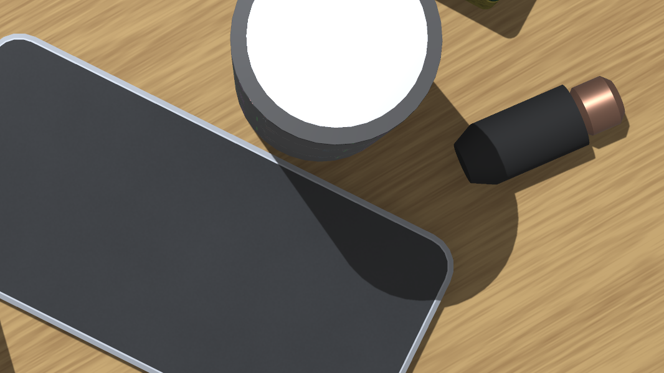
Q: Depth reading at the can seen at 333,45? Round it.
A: 52 centimetres
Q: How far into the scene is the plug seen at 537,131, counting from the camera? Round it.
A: 63 centimetres
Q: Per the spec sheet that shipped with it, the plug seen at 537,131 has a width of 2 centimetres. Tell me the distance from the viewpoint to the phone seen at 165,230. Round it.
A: 65 centimetres
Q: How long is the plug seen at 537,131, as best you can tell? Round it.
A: 5 centimetres
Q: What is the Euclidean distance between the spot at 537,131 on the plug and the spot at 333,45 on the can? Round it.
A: 13 centimetres
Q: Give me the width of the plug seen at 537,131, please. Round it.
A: 2 centimetres
